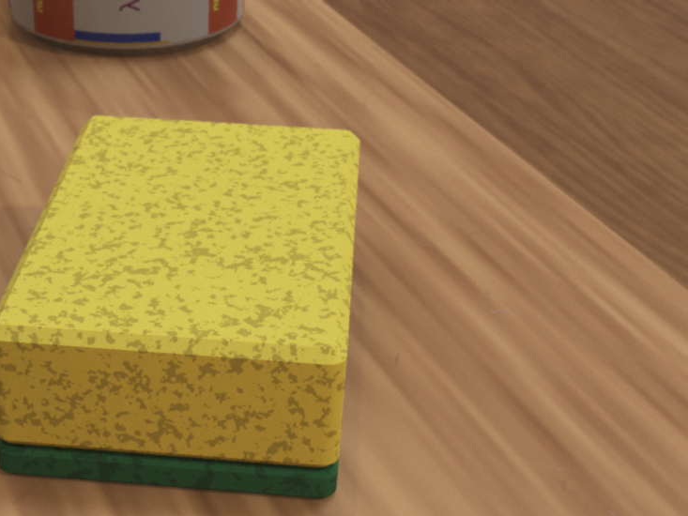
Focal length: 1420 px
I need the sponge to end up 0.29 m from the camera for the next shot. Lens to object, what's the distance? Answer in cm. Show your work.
Physical size ≈ 5.9 cm
Opposite edges: (4, 293), (348, 315)
Size in pixels = √((348 − 4)² + (315 − 293)²) = 345 px
Depth = focal length × physical size ÷ size in pixels = 1420 × 5.9 ÷ 345 = 24.3 cm
